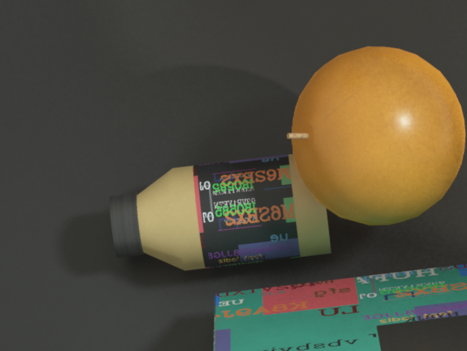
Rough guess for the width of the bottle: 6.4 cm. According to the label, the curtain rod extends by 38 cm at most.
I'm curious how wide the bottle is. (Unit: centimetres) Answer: 5 centimetres
